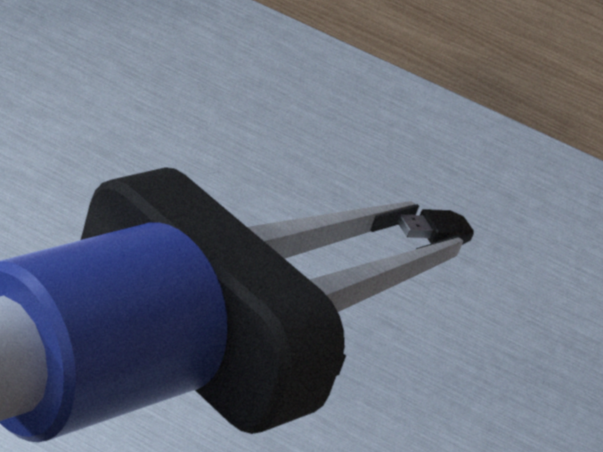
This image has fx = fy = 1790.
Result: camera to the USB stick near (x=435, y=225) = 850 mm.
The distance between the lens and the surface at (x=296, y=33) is 1228 mm.
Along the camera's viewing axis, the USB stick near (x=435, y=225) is 850 mm out.
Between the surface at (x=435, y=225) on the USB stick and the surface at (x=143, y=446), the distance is 300 mm.
